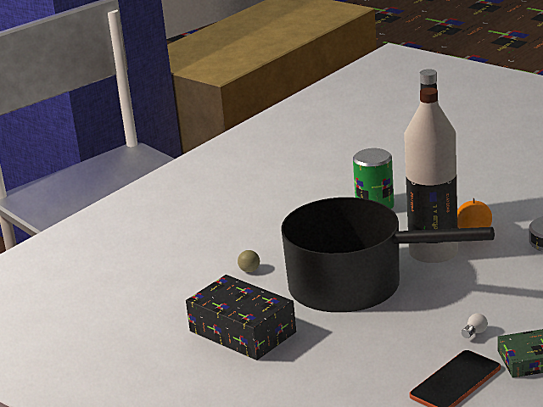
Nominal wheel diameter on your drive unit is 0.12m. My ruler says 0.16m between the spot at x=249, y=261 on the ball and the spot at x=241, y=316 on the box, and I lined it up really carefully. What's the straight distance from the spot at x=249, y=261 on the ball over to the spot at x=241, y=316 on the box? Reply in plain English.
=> From what you told me, 0.16m.
